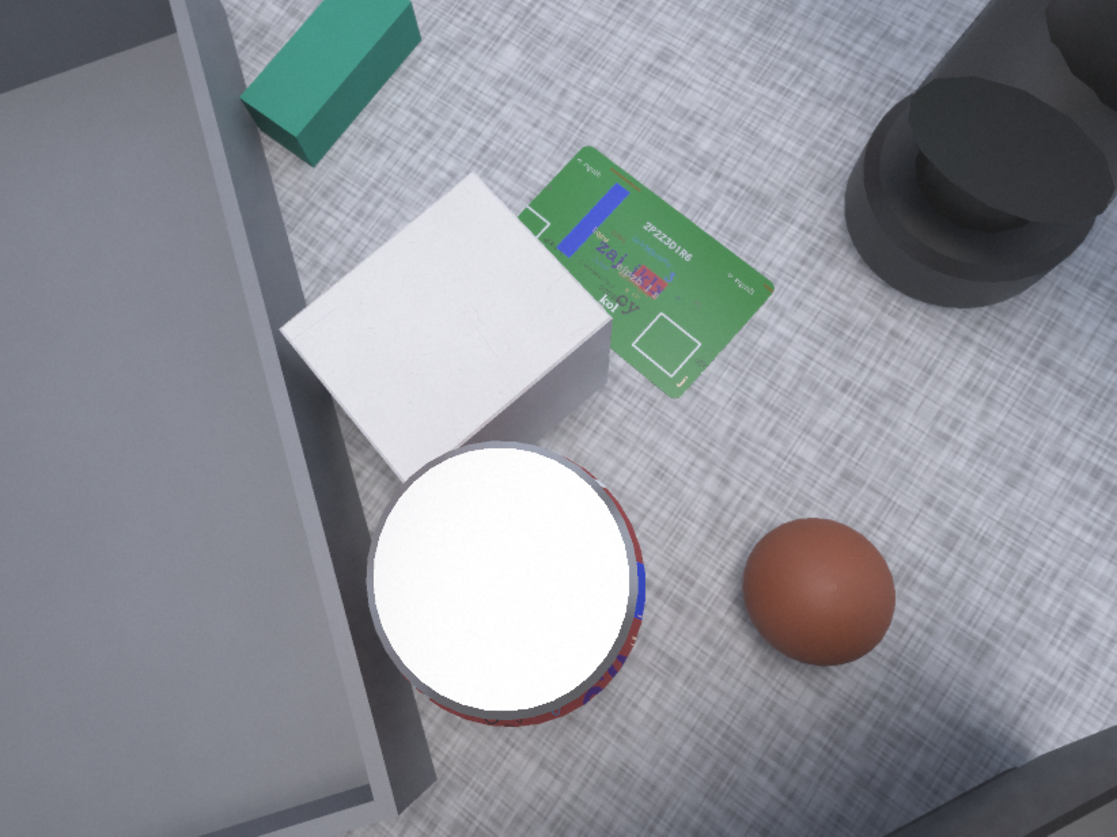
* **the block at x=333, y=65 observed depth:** 39 centimetres
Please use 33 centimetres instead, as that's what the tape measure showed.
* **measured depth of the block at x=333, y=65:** 33 centimetres
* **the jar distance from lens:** 20 centimetres
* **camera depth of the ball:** 25 centimetres
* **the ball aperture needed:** 4 centimetres
